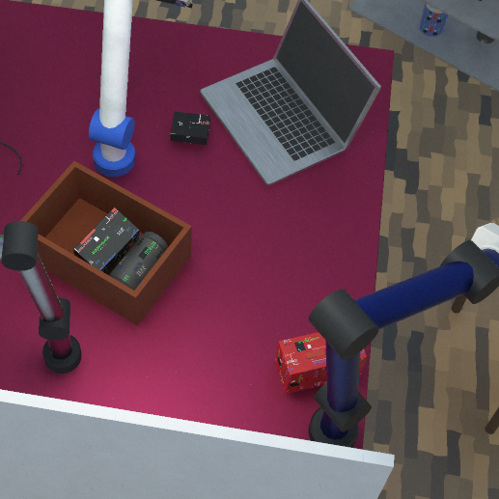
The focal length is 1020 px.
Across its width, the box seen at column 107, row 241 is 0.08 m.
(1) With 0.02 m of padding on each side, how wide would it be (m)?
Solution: 0.12 m
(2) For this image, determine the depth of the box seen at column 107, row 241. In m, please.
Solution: 2.04 m
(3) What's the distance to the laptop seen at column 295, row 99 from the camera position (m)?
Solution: 2.39 m
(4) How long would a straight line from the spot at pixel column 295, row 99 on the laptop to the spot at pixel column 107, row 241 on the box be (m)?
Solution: 0.63 m
